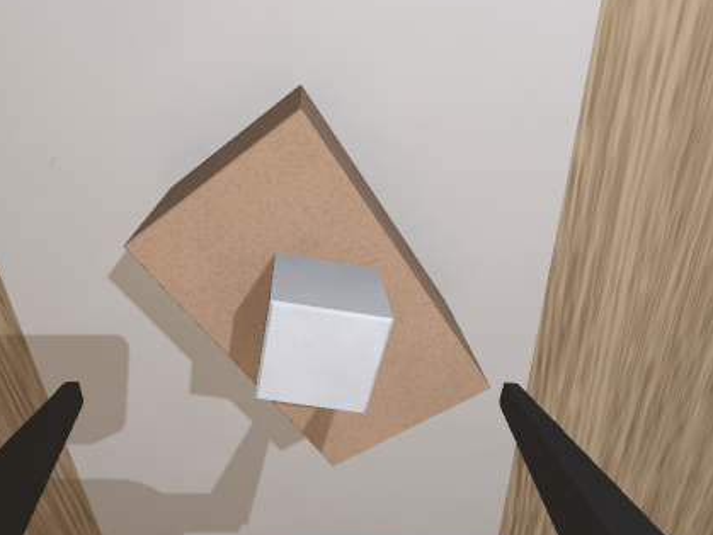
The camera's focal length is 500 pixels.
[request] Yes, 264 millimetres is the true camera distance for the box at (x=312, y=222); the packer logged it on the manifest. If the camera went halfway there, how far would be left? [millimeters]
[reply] 132
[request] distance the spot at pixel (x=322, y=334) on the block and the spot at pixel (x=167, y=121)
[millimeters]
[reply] 212
